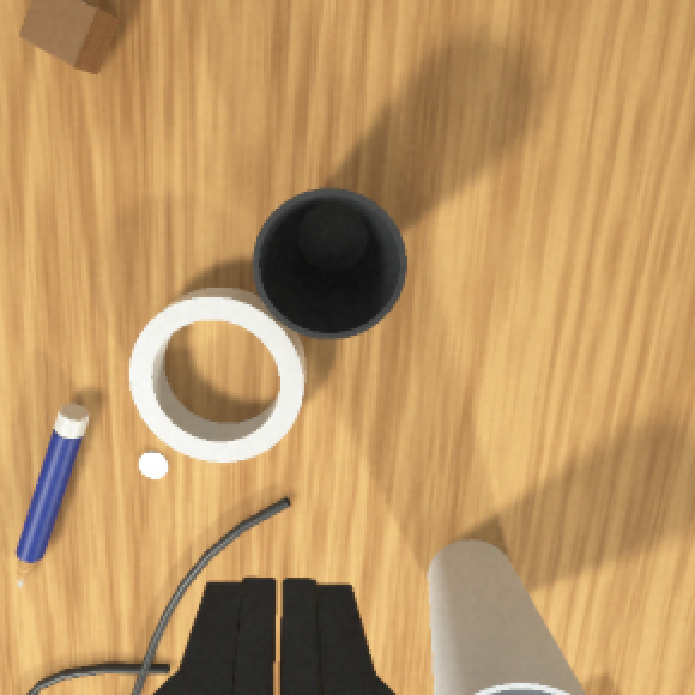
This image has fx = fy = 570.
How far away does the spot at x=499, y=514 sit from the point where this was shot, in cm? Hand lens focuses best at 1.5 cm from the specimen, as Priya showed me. Roughly 38.7 cm from the viewpoint.
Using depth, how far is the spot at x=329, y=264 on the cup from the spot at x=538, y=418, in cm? It comes to 15.7 cm.
